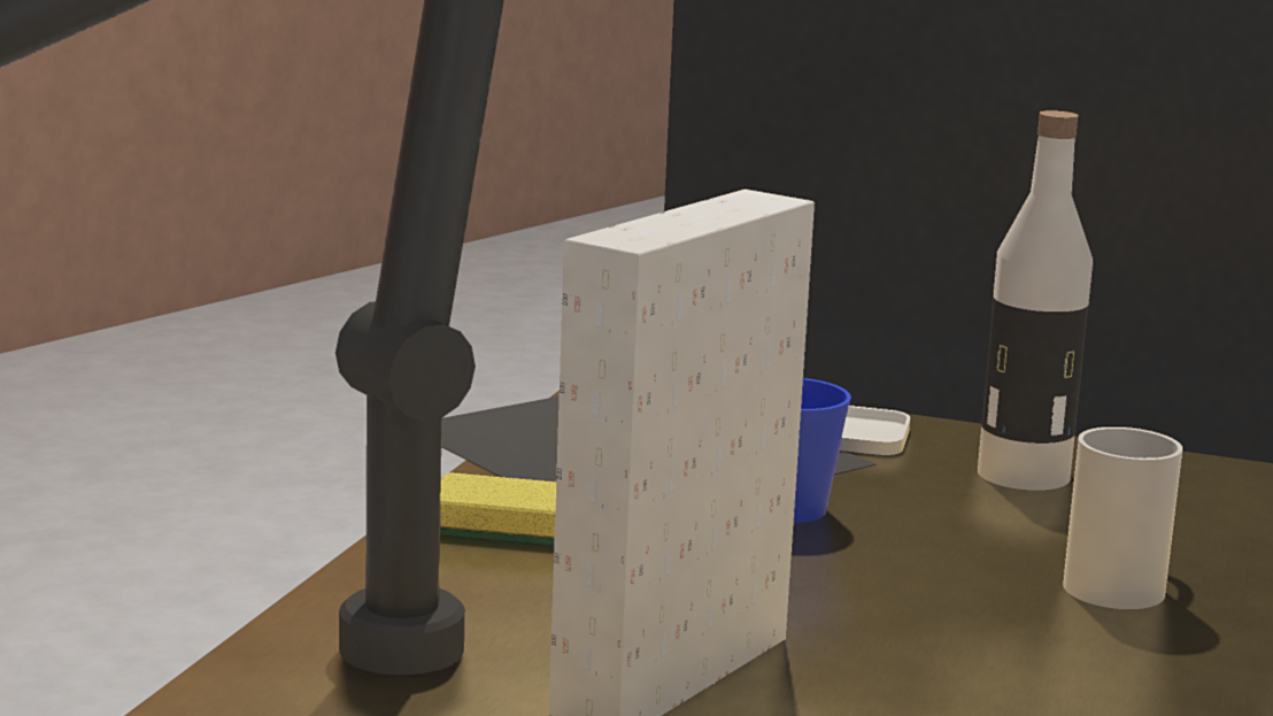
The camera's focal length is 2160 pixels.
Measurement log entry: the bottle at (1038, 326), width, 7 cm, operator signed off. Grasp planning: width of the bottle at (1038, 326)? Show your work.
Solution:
Physical size = 7.0 cm, as given
There's nothing to calculate: the width is 7.0 cm.
